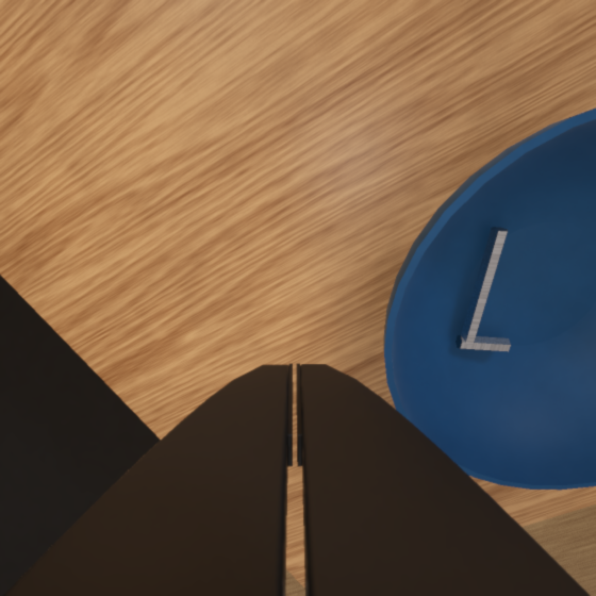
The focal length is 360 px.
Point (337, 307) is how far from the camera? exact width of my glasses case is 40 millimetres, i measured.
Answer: 198 millimetres
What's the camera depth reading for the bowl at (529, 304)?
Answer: 190 millimetres
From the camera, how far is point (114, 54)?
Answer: 152 millimetres
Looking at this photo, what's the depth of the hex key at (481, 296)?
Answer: 179 millimetres
